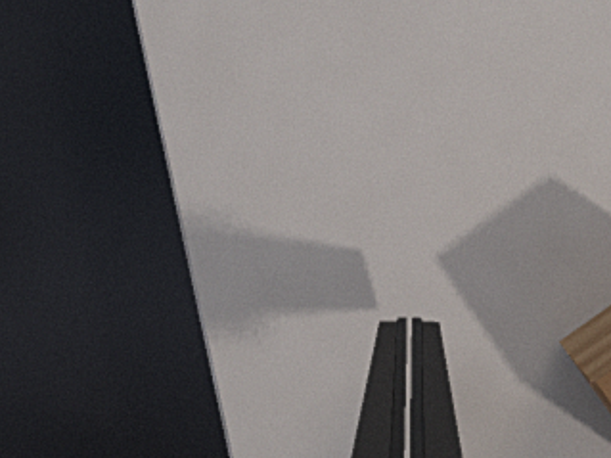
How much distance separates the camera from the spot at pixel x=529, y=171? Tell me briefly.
Maybe 13 cm.

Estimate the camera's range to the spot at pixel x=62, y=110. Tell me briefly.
Somewhere near 88 cm.

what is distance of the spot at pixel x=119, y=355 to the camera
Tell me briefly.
Roughly 86 cm from the viewpoint.

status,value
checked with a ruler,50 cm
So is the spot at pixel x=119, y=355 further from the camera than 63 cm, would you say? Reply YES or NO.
NO

